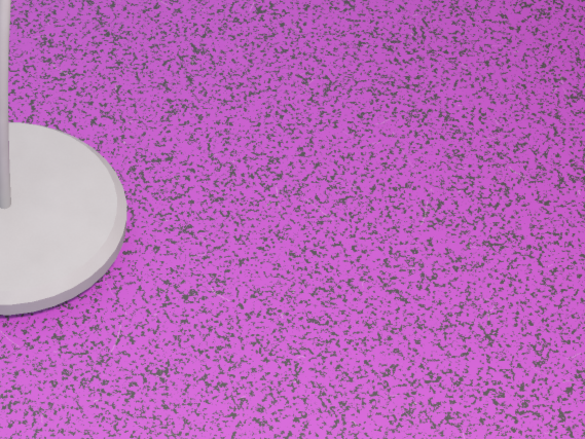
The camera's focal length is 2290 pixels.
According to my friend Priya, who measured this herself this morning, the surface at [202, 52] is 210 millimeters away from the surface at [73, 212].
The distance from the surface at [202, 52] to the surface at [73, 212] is 210 millimeters.
